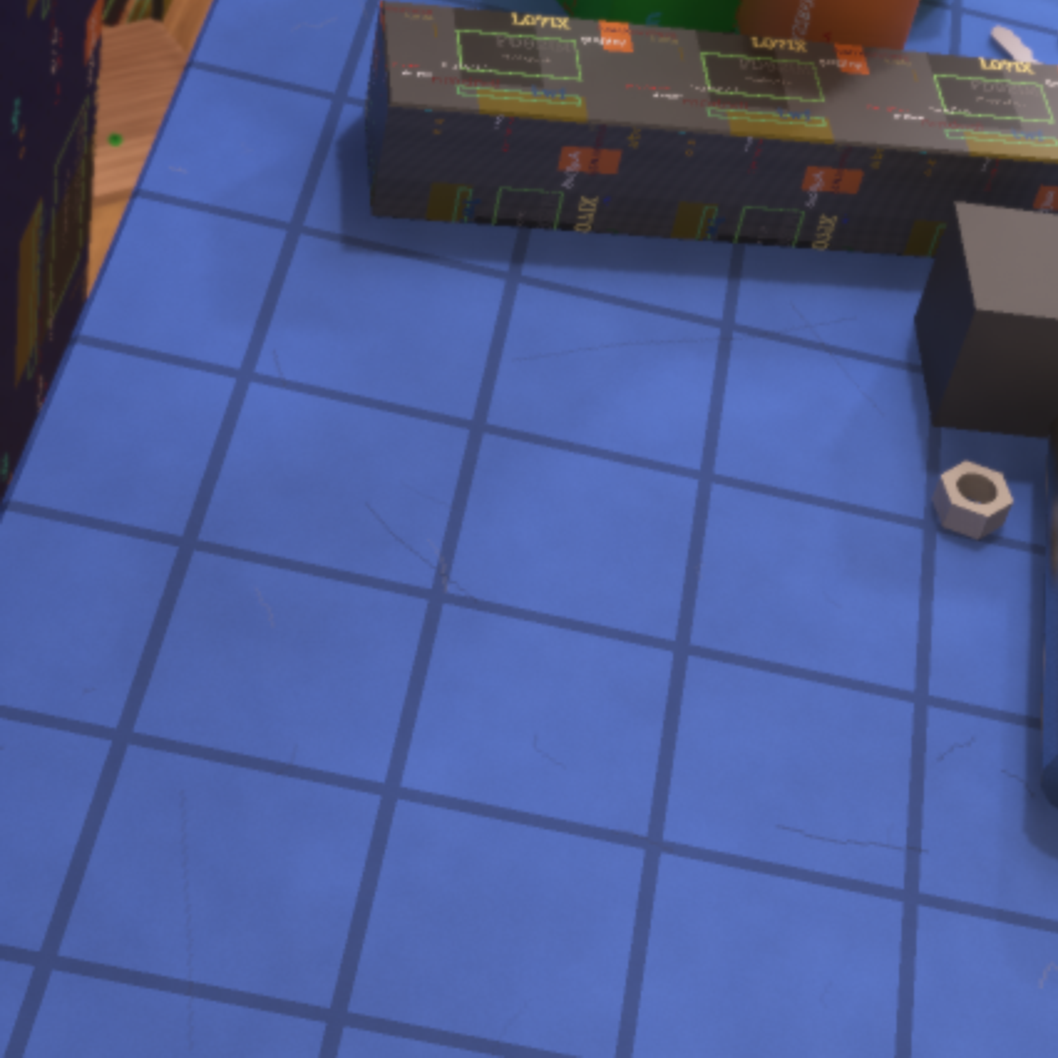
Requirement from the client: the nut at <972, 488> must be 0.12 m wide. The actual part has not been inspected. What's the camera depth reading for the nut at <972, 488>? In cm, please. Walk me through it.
Physical size ≈ 1.7 cm
Opposite edges: (938, 488), (1006, 512)
Apparent size = √((1006 − 938)² + (512 − 488)²) = 72 px
Focal length ≈ 2610 px
Distance from the camera = focal length × physical size / apparent size = 2610 × 1.7 / 72 = 61.6 cm
